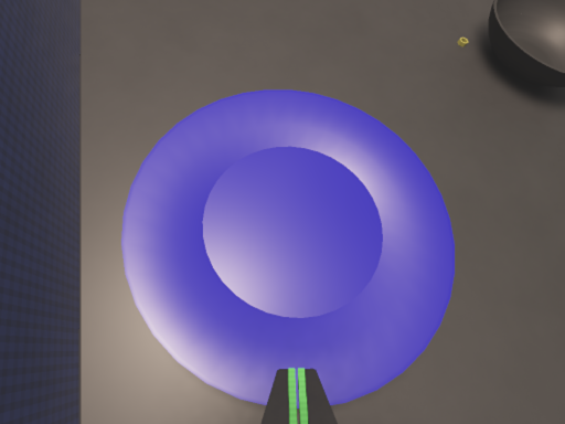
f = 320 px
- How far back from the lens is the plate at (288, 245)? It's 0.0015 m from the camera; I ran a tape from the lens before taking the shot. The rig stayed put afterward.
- 0.0015 m can't be right. It looks like about 0.246 m.
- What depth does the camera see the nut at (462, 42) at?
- 0.377 m
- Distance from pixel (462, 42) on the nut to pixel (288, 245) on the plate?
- 0.338 m
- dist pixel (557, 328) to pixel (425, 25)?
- 0.353 m
